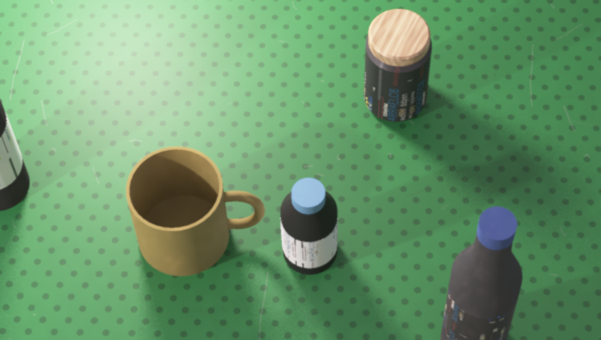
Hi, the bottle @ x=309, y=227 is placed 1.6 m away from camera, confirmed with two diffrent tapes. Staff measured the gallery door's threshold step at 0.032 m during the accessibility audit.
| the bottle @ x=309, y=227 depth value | 1.6 m |
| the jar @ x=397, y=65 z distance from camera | 1.7 m |
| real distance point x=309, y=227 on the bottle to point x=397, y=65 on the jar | 0.2 m |
